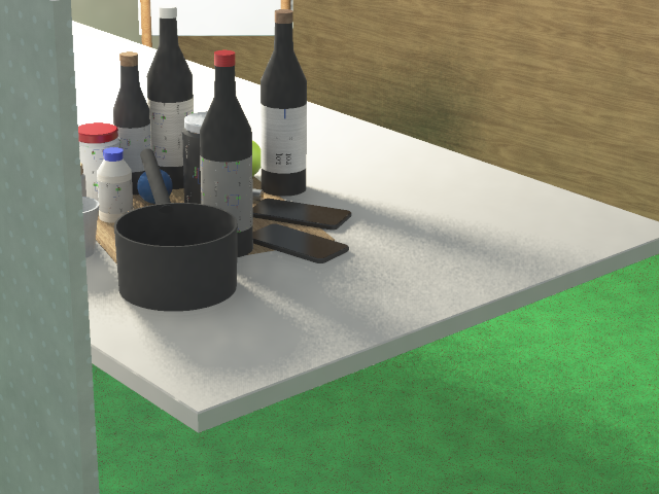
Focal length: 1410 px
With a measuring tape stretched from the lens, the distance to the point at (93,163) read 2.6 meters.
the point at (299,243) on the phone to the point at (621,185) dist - 2.89 meters
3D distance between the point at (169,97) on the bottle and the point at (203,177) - 0.34 meters
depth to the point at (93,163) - 2.6 meters
